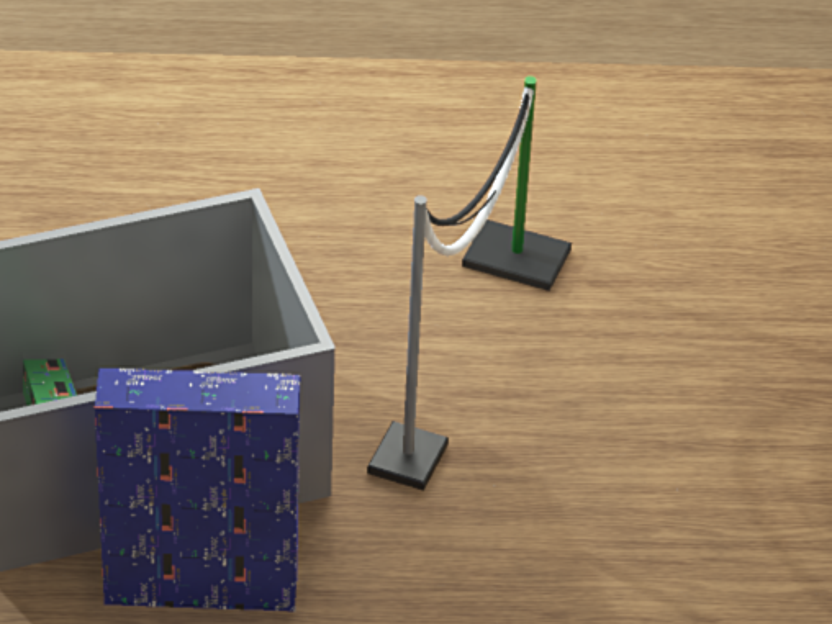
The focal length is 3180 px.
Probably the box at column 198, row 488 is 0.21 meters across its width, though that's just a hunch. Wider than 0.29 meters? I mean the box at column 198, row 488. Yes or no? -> no
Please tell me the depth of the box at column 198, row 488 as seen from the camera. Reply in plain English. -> Around 3.16 meters.
